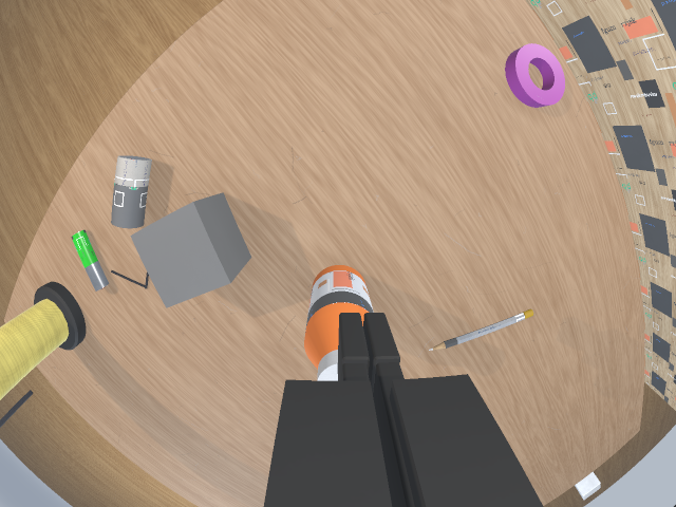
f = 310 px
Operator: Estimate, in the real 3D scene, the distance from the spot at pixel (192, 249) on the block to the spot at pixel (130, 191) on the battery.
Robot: 9.2 centimetres.
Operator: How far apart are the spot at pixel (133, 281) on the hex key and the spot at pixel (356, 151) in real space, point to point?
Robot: 25.4 centimetres.
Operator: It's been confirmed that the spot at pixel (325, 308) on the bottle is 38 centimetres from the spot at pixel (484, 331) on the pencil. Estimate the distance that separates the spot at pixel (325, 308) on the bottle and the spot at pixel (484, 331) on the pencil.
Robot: 38 centimetres.
